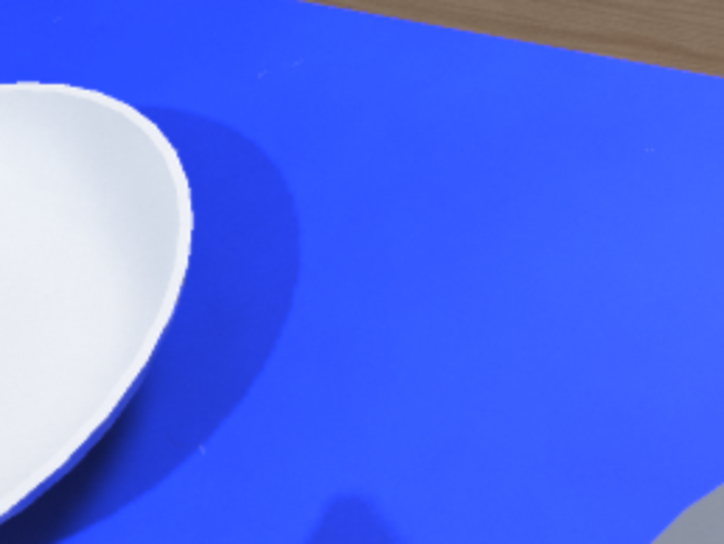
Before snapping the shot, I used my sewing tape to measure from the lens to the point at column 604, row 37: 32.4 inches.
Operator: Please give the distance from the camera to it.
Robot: 32.4 inches
